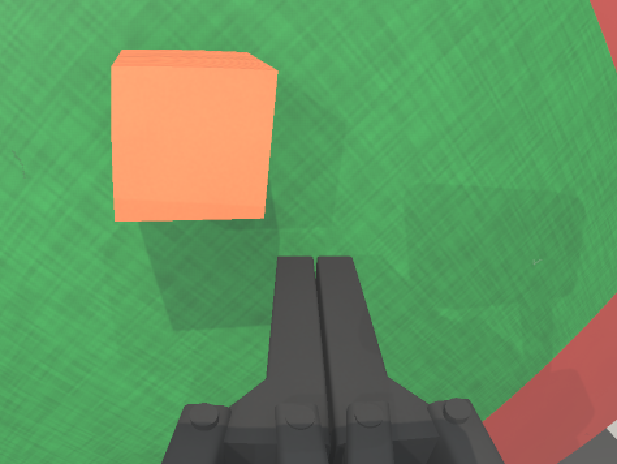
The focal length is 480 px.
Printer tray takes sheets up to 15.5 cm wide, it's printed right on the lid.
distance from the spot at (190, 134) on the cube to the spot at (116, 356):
8.6 cm
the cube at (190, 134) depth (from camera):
8.2 cm
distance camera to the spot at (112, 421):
14.7 cm
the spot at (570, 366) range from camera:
23.2 cm
